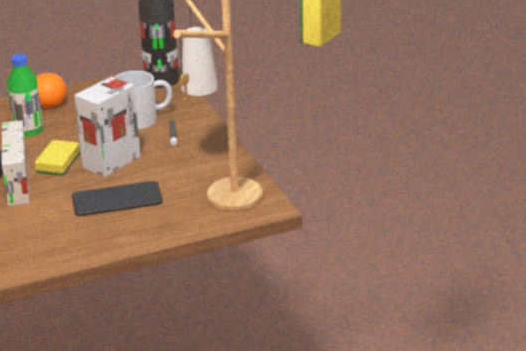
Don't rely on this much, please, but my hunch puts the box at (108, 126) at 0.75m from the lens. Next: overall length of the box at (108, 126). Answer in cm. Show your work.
Distance from the camera ≈ 225.7 cm
Opposite edges: (103, 81), (111, 172)
Size in the image = √((111 − 103)² + (172 − 81)²) = 91 px
Focal length ≈ 1190 px
Real size = distance from the camera × size in the image / focal length = 225.7 × 91 / 1190 = 17.3 cm
